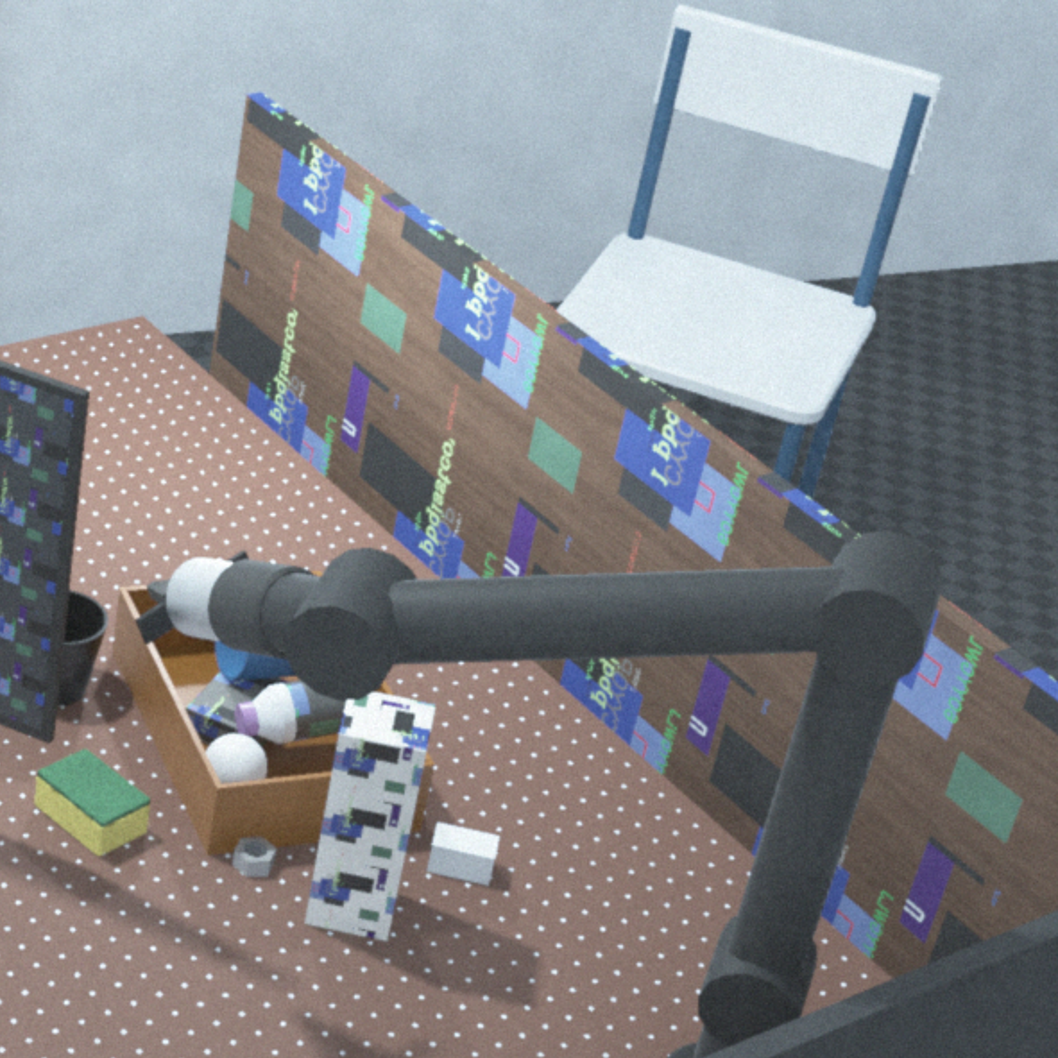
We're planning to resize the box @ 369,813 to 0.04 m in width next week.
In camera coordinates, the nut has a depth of 2.29 m.
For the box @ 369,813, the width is 0.07 m.
